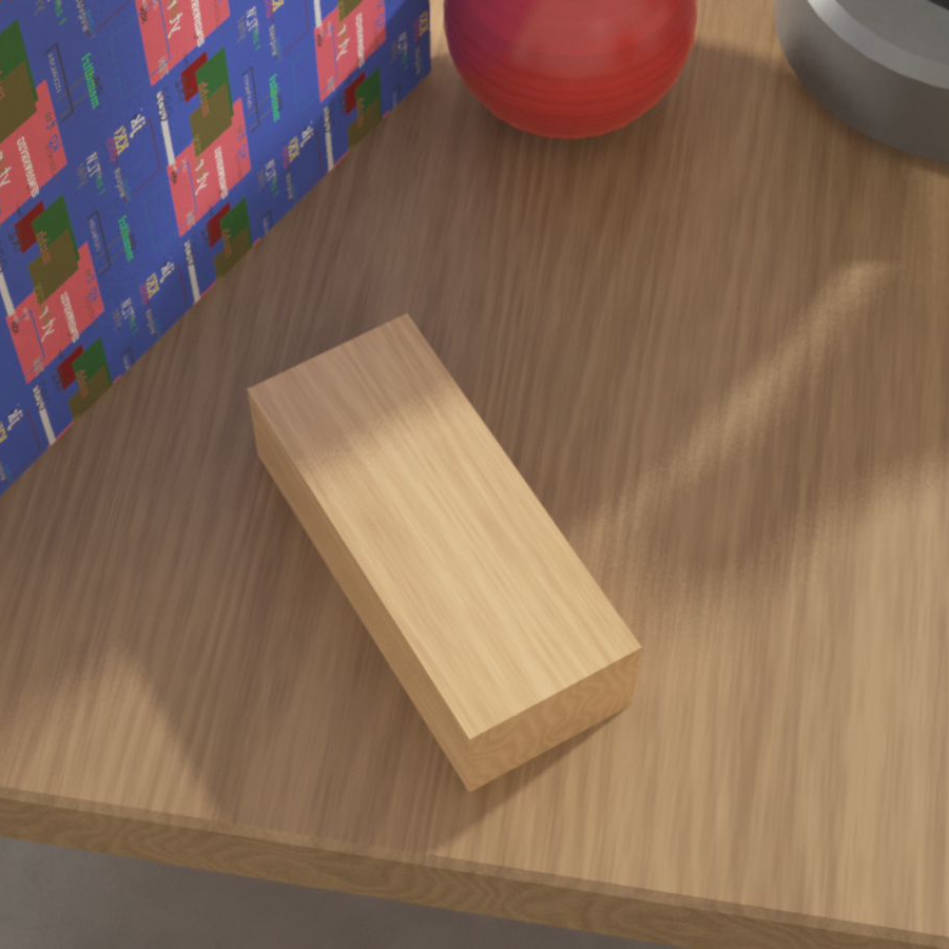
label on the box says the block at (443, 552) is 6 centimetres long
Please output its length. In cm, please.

6 centimeters

